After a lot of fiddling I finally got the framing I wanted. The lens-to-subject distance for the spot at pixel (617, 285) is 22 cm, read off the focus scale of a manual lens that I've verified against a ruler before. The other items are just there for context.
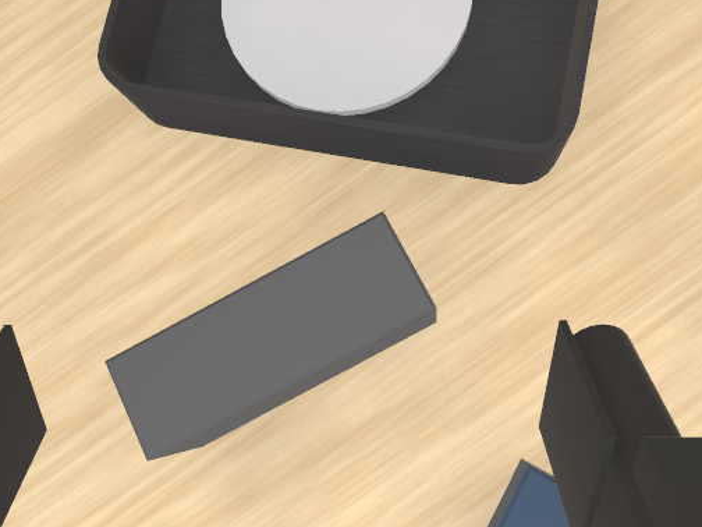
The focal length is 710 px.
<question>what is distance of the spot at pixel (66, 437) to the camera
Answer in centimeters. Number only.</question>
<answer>23.3</answer>
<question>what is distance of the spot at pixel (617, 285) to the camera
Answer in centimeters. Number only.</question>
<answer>22</answer>
